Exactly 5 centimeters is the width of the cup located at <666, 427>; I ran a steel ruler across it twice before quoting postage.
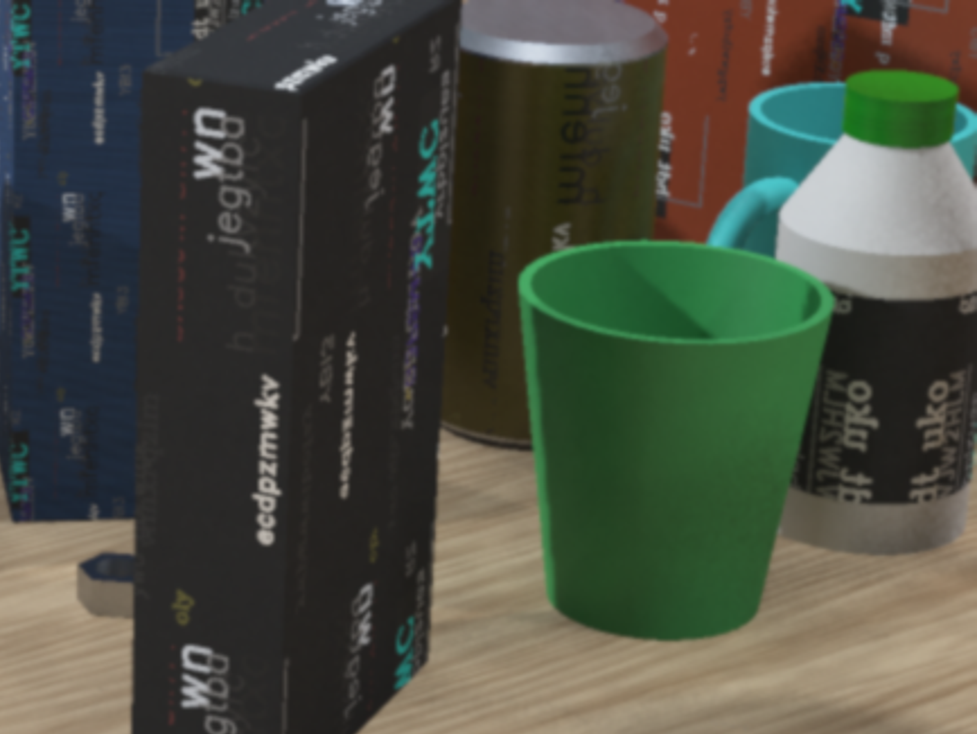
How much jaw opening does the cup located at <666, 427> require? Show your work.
True size = 5.0 cm (your figure)
Answer: 5.0 cm
